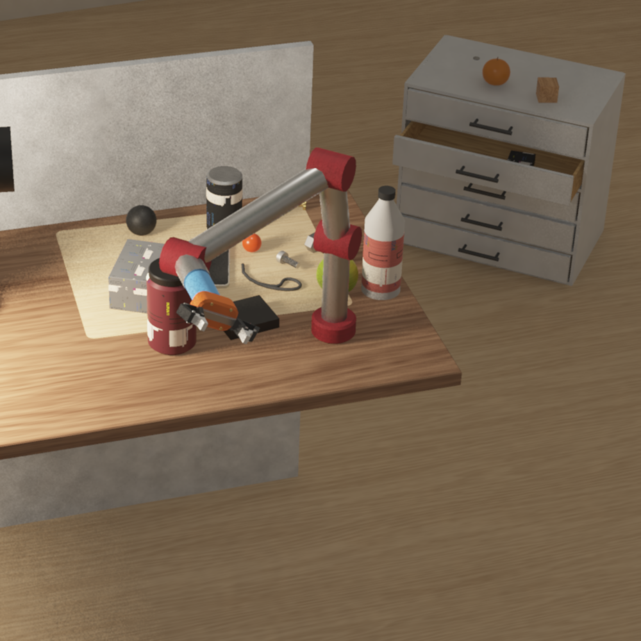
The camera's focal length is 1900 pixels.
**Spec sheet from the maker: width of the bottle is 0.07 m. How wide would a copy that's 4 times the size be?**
0.28 m

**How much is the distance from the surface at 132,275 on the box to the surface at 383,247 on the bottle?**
0.45 m

